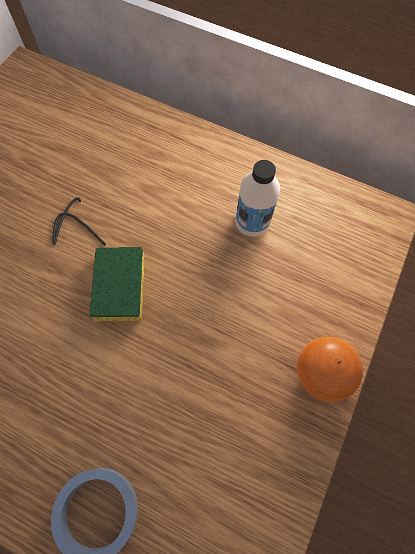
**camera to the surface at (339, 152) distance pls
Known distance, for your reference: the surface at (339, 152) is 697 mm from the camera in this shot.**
697 mm

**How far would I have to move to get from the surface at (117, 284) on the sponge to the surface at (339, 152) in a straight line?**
roughly 429 mm

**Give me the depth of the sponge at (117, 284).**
roughly 551 mm

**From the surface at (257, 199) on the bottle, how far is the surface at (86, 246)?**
roughly 255 mm

